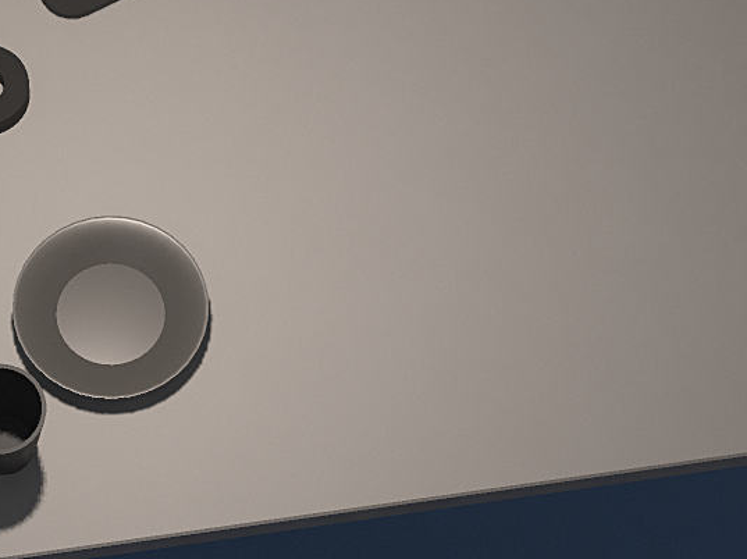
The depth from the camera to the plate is 1.62 m.
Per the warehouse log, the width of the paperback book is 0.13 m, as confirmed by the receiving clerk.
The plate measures 0.14 m across.
